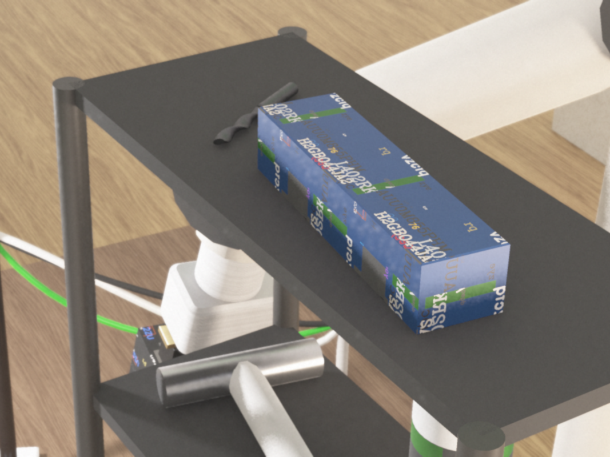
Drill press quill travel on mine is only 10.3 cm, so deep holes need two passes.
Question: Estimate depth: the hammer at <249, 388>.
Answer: 96.4 cm

